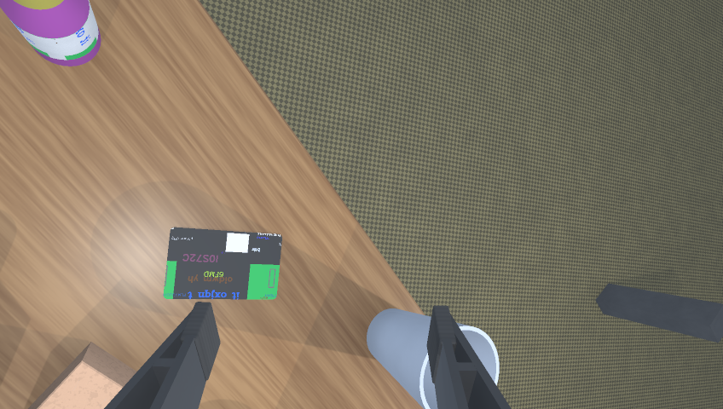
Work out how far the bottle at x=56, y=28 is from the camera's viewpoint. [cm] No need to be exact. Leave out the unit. 24
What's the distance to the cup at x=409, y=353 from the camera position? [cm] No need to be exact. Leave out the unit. 32
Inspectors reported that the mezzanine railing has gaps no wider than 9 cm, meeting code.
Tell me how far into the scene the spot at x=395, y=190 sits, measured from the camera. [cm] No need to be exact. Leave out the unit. 125
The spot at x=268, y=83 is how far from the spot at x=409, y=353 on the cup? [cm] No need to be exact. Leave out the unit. 92
